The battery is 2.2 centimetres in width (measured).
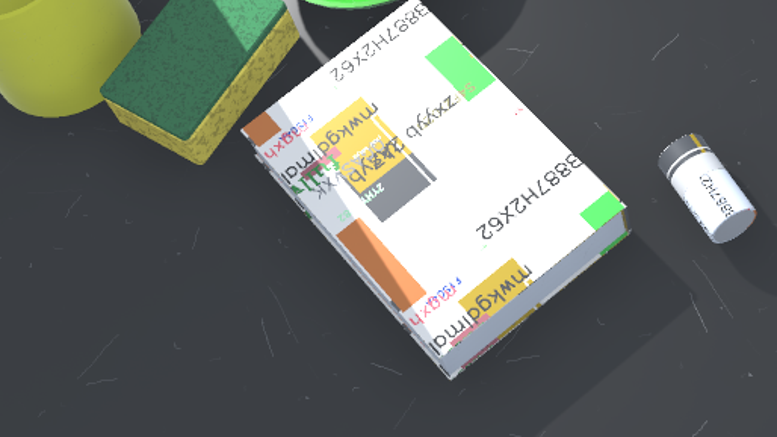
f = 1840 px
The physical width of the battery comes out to 2.2 centimetres.
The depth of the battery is 78.8 centimetres.
